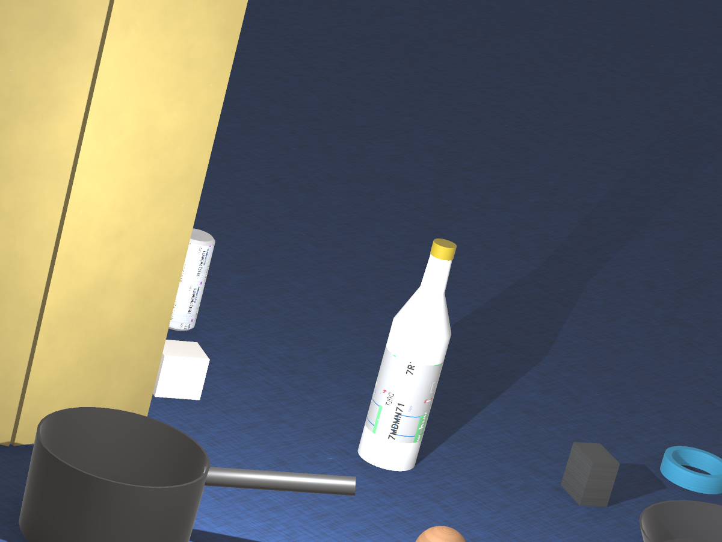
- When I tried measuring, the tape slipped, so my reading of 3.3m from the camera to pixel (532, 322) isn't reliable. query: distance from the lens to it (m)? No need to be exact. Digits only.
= 4.3
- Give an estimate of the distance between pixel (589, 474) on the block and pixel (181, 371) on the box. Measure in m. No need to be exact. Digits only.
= 0.5
